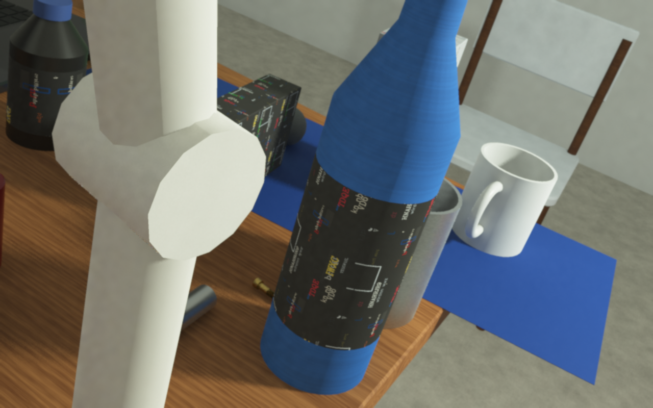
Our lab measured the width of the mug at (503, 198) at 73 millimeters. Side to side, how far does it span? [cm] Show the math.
Physical size ≈ 7.3 cm (given)
Answer: 7.3 cm
